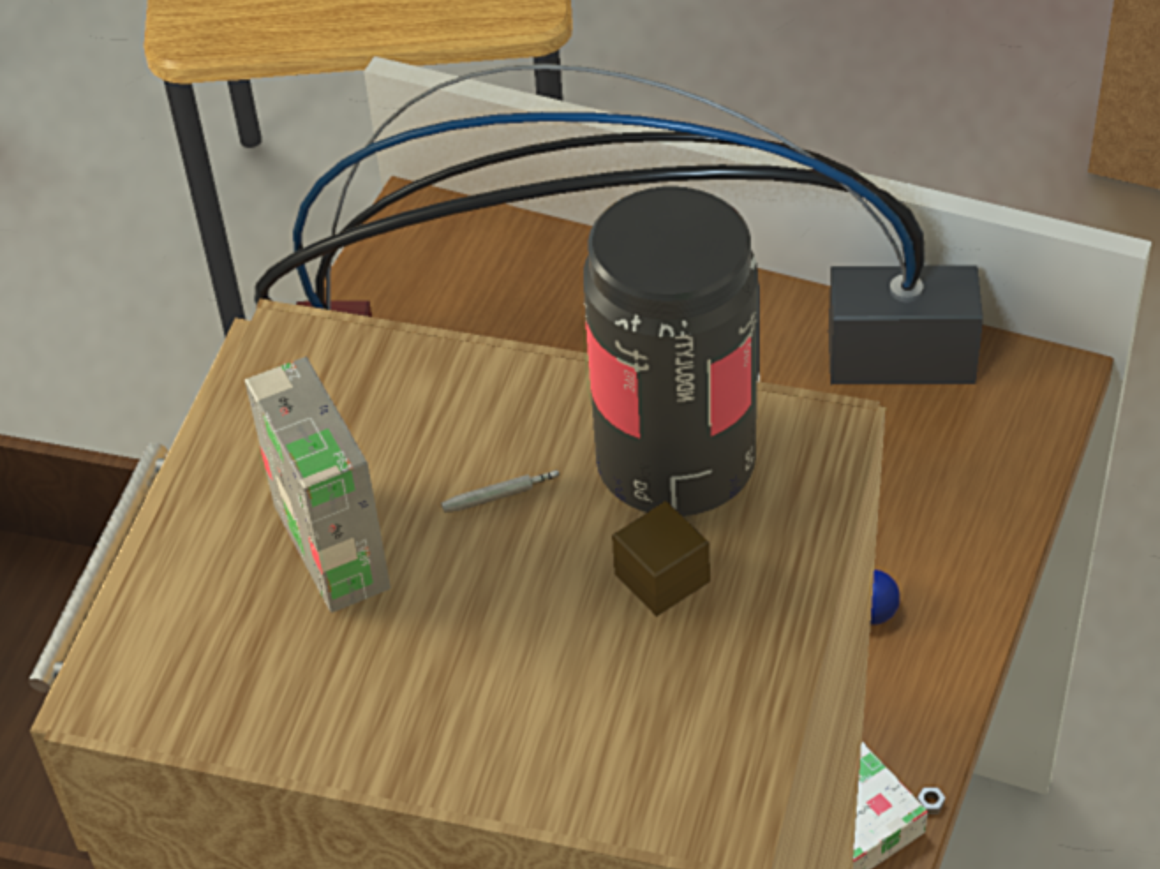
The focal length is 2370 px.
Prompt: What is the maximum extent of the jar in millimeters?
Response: approximately 145 millimetres

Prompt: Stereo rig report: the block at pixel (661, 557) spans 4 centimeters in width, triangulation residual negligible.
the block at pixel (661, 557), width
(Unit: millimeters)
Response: 40 millimetres

